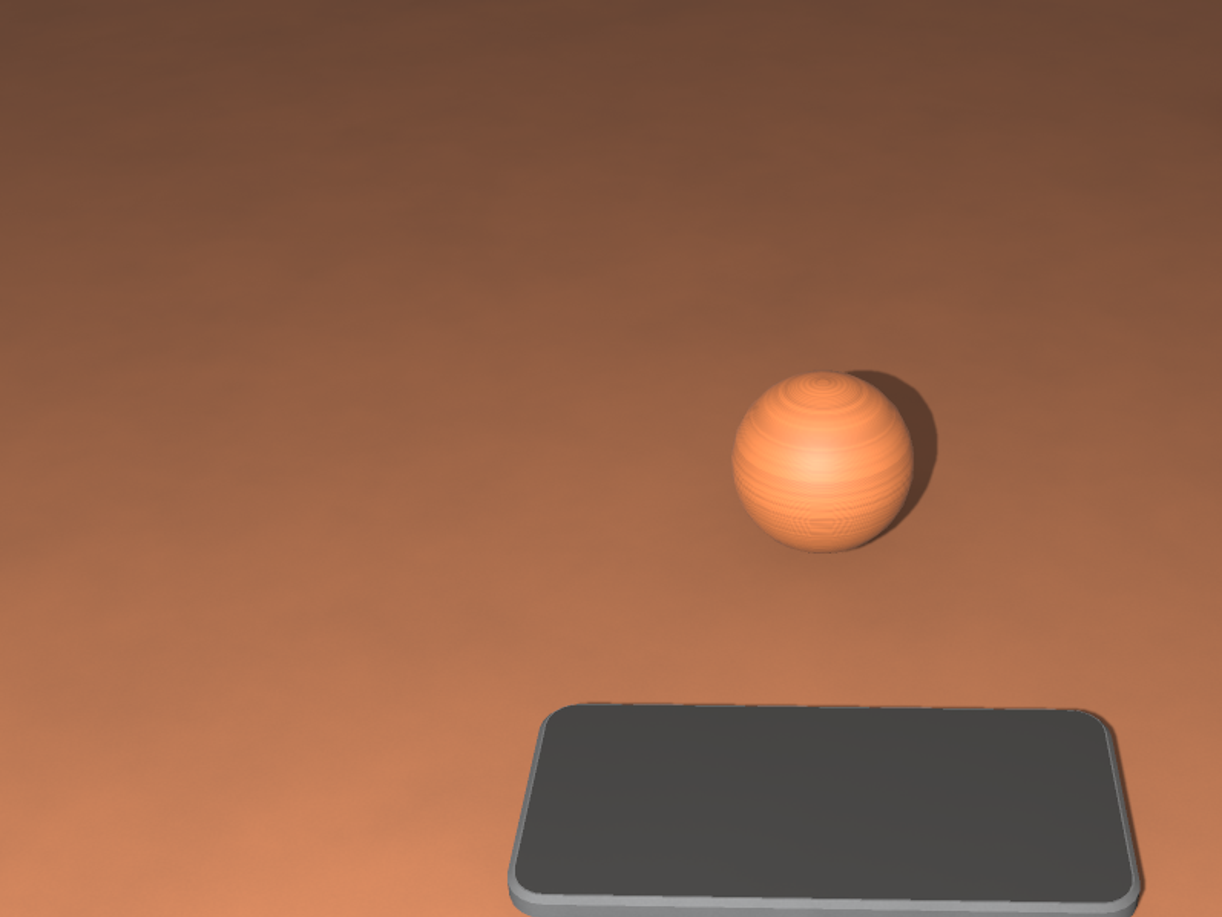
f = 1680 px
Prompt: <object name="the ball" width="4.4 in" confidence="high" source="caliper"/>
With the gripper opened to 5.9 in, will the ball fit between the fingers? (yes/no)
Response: Yes

